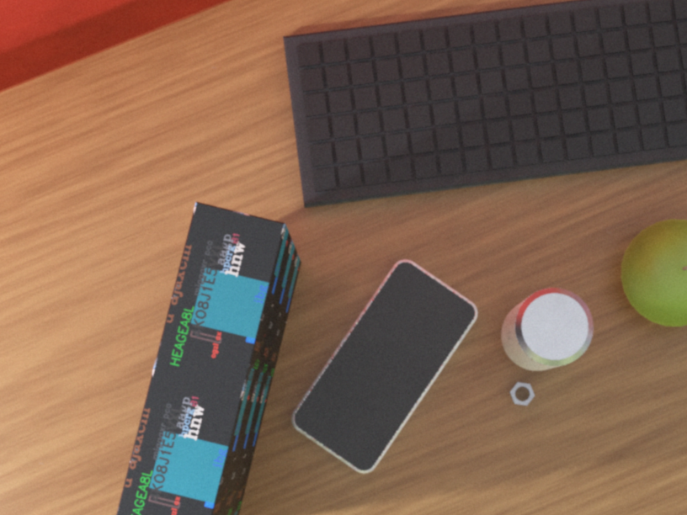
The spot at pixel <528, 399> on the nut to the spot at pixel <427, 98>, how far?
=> 9.3 in
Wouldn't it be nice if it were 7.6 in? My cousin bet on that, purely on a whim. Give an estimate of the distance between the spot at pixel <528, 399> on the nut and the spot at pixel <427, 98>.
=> 9.3 in
